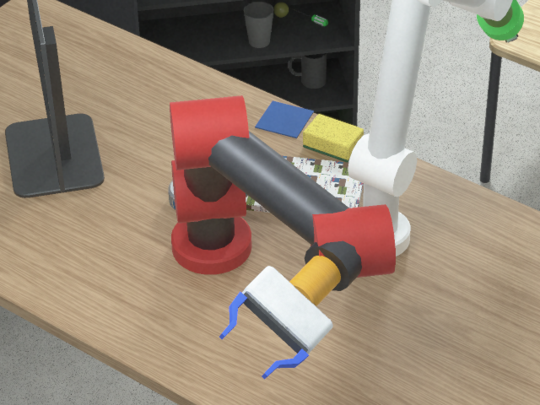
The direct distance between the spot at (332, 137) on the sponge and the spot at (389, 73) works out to 0.4 m.
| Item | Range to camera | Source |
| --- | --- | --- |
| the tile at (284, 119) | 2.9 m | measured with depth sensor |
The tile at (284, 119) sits 2.9 m from the camera.
